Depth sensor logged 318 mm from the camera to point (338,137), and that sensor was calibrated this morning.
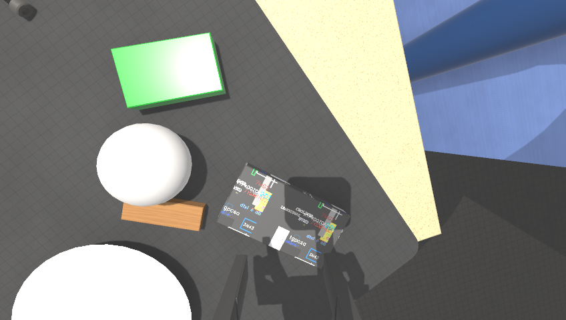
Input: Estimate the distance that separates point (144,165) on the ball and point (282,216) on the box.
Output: It comes to 158 mm.
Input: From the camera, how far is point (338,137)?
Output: 318 mm.
